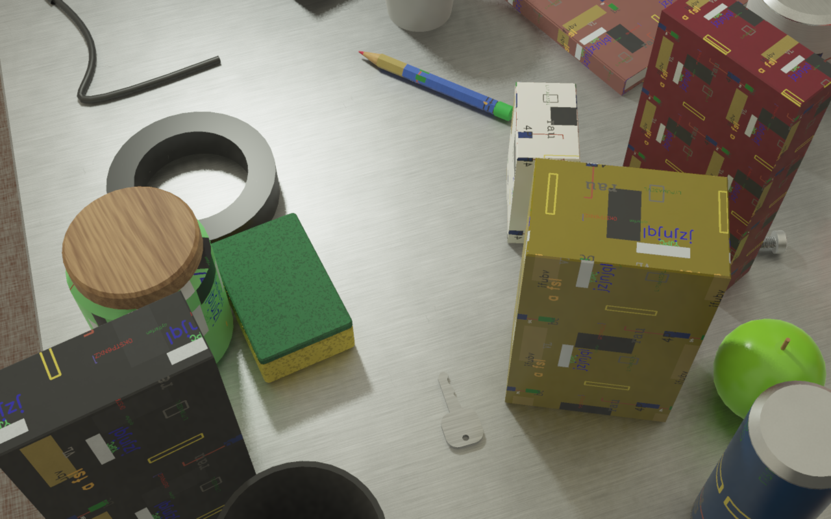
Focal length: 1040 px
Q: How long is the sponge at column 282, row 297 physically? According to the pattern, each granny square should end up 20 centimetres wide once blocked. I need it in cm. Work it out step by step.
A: Distance ≈ 64.3 cm
Endpoints: (252, 228), (314, 362)
Apparent span = √((314 − 252)² + (362 − 228)²) = 148 px
Real span = distance × apparent span / focal length = 64.3 × 148 / 1040 = 9.2 cm
